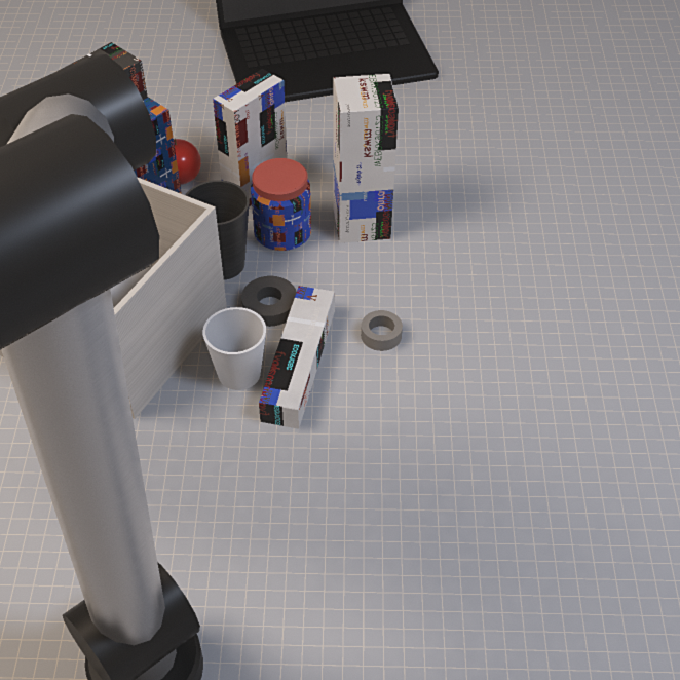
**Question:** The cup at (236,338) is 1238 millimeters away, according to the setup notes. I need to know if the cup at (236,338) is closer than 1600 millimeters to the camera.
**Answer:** yes

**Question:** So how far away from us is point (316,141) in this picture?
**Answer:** about 1542 millimeters

